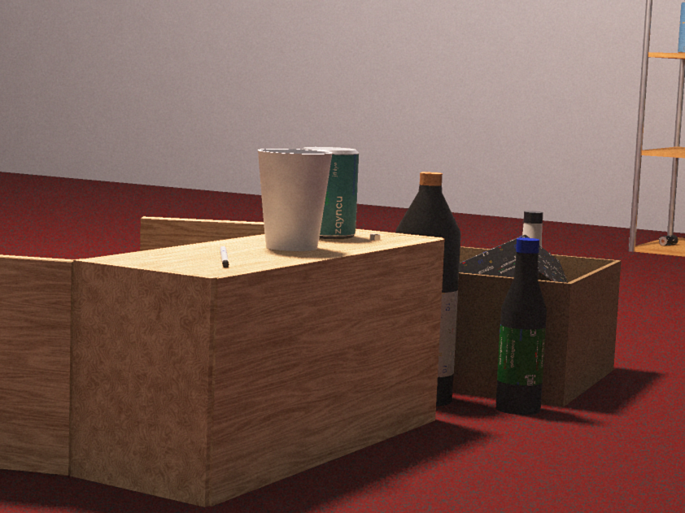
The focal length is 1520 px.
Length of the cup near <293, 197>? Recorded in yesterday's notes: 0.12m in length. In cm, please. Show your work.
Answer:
Actual span ≈ 12.0 cm (your figure)
There's nothing to calculate: the length is 12.0 cm.
